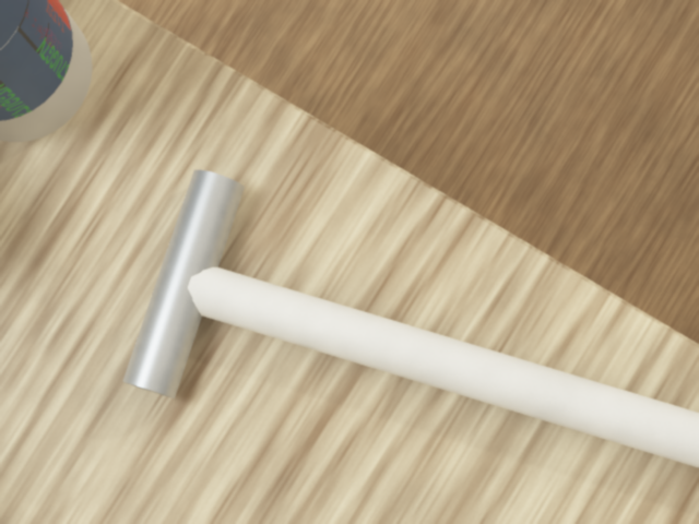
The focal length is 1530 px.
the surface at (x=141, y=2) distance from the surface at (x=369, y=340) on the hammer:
0.955 m
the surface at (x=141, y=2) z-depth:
1.601 m
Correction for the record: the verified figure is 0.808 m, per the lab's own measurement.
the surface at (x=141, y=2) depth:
0.808 m
